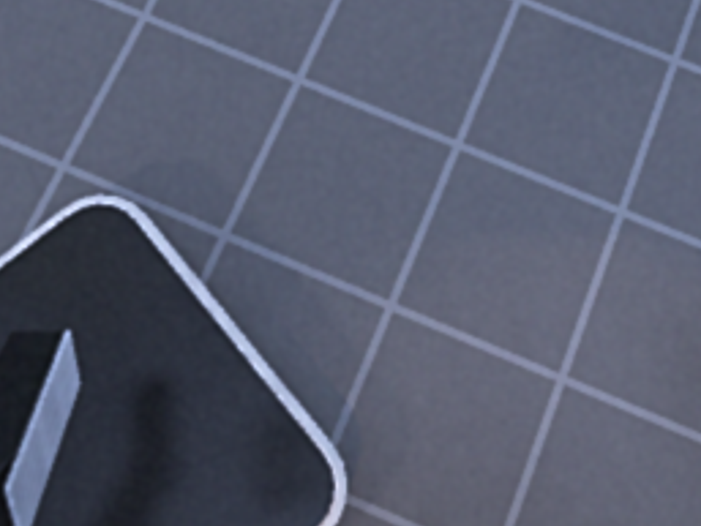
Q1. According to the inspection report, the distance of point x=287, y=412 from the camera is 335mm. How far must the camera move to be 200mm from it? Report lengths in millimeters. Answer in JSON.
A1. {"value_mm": 135}

